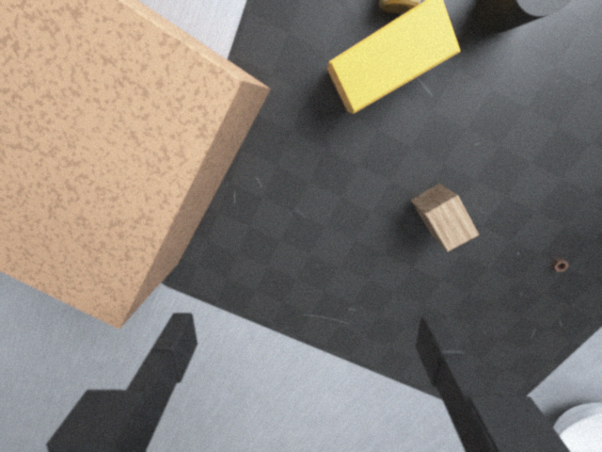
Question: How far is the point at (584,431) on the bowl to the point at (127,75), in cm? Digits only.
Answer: 52.8

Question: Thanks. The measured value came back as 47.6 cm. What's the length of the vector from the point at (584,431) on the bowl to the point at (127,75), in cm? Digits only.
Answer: 47.6

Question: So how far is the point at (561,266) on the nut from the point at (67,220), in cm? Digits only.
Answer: 33.6

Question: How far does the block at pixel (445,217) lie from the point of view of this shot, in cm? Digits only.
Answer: 19.7

